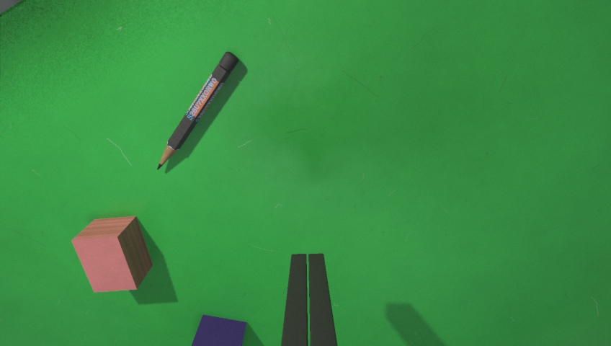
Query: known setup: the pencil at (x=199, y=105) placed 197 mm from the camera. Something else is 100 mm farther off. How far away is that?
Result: 297 mm
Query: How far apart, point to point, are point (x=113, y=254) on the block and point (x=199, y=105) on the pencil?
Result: Roughly 110 mm
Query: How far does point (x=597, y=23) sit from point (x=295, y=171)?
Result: Roughly 183 mm
